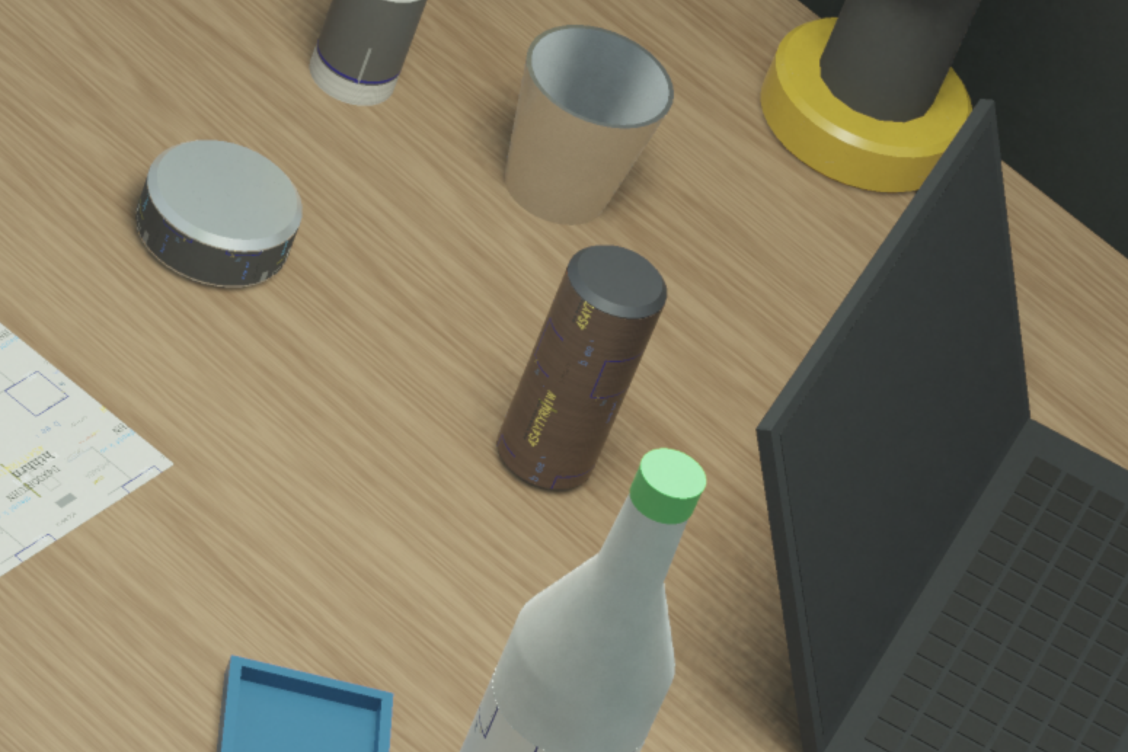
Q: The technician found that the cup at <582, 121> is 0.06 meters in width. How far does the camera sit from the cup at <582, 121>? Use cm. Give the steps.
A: Actual span = 6.0 cm (from the question)
Opposite edges: (521, 87), (634, 161)
Span in pixels = sqrt((634 - 521)**2 + (161 - 87)**2) = 135 px
Focal length ~ 5360 px
Distance = focal length * actual span / span in pixels = 5360 * 6.0 / 135 = 238.2 cm
